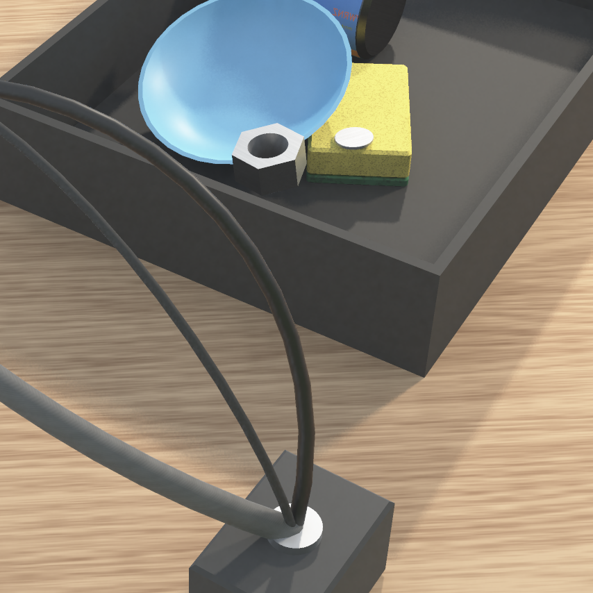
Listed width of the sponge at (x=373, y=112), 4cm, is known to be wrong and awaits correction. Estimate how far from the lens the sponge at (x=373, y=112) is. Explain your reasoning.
Actual size: about 5.3 cm
Edge pixels: (325, 122), (410, 126)
Size in pixels = sqrt((410 - 325)^2 + (126 - 122)^2) = 85 px
Focal length: about 1440 px
Depth = focal length * actual size / size in pixels = 1440 * 5.3 / 85 = 89.8 cm
